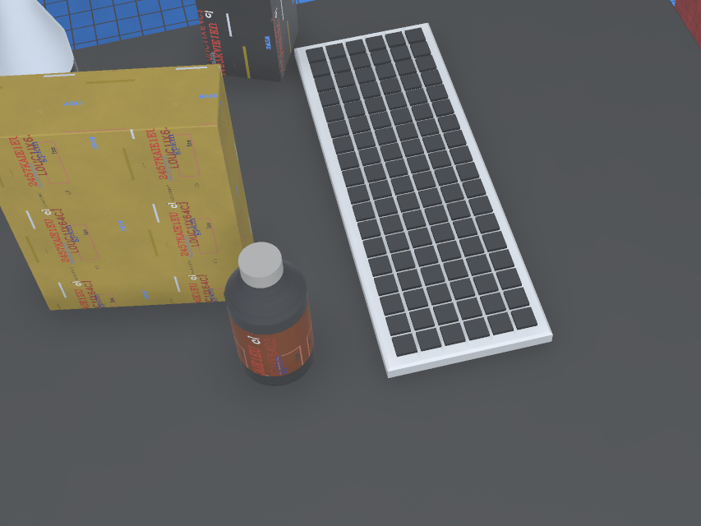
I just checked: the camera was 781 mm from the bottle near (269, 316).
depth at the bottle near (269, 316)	781 mm
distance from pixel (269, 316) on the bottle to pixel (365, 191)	198 mm
